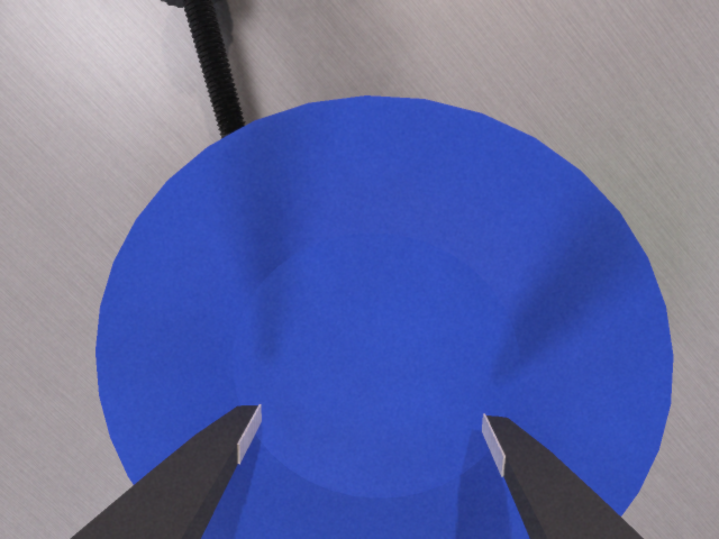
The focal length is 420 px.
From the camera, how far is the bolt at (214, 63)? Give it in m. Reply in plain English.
The bolt at (214, 63) is at a depth of 0.111 m.

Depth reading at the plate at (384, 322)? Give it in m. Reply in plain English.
Along the camera's viewing axis, the plate at (384, 322) is 0.133 m out.

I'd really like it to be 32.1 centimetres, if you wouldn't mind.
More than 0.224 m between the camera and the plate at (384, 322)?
Nope.

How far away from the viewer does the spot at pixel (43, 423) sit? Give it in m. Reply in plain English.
Seen from the camera, the spot at pixel (43, 423) lies at a depth of 0.155 m.

